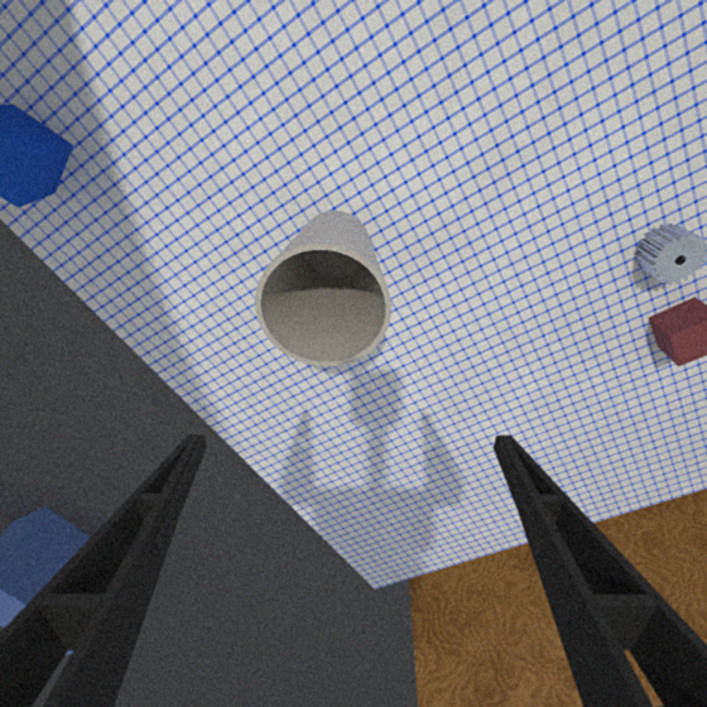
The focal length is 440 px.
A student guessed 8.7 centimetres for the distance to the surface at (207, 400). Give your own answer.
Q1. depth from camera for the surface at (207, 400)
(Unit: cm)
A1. I'd estimate 38.8 centimetres.

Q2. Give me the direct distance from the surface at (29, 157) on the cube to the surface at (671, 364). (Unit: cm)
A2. It comes to 46.2 centimetres.

